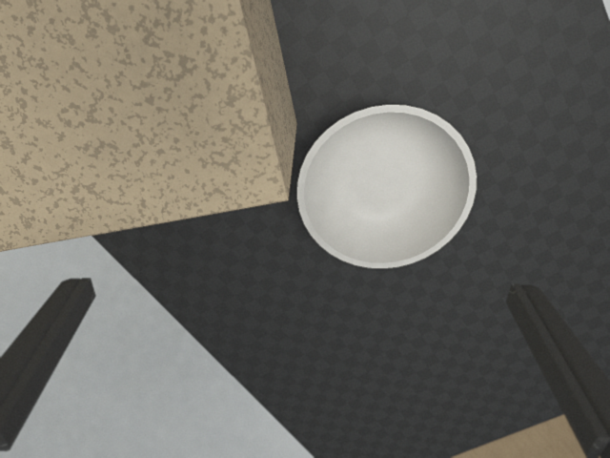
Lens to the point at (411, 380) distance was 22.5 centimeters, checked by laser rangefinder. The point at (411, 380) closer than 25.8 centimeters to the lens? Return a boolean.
True
